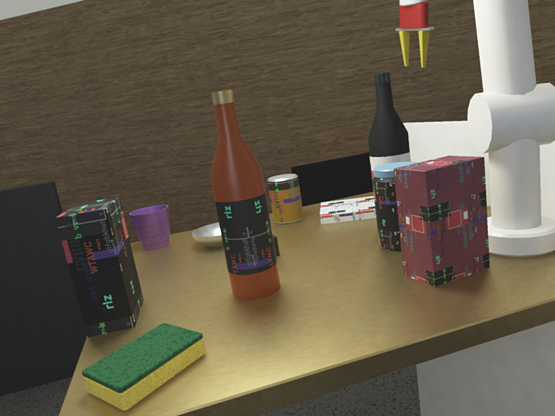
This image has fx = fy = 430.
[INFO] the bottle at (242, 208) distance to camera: 604 mm
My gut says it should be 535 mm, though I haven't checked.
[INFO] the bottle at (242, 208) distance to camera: 604 mm
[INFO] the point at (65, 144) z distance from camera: 4506 mm
